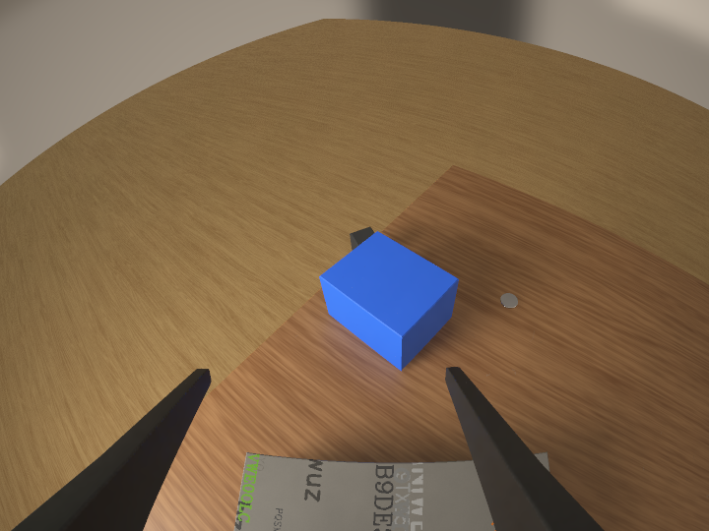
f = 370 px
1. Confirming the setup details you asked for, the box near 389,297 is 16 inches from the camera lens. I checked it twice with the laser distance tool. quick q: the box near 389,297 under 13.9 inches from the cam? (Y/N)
N.
